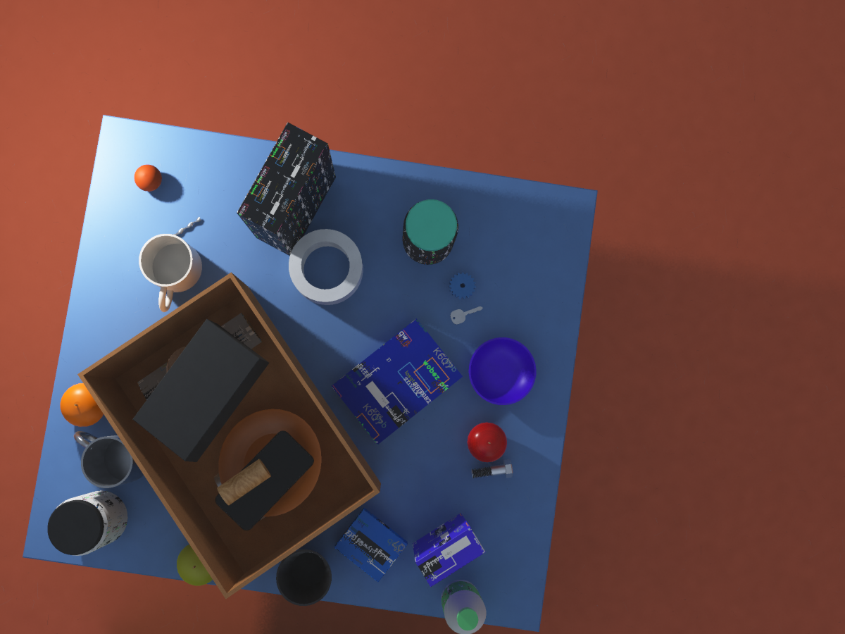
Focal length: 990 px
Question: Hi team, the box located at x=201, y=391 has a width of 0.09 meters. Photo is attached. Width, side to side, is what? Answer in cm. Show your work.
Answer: Actual span ≈ 9.0 cm (your figure)
No estimate is needed, so the answer is 9.0 cm.
